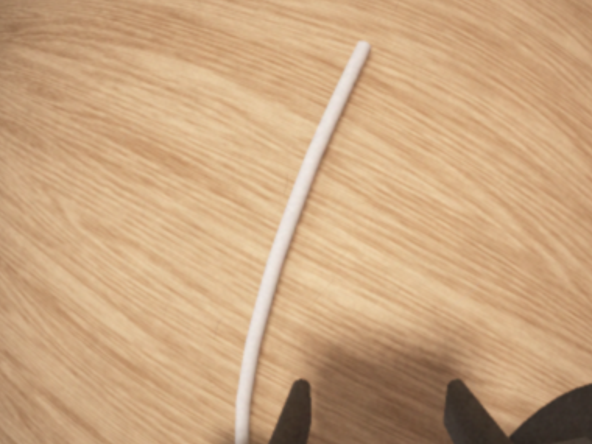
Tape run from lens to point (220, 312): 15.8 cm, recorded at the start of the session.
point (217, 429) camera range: 15.5 cm
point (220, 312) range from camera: 15.8 cm
